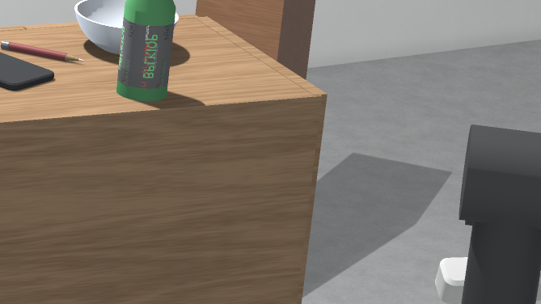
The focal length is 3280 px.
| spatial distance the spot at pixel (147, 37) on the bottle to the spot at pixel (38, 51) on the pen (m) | 0.18 |
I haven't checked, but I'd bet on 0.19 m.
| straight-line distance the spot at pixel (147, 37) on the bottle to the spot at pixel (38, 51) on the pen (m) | 0.18 |
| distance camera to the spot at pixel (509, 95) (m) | 7.64 |
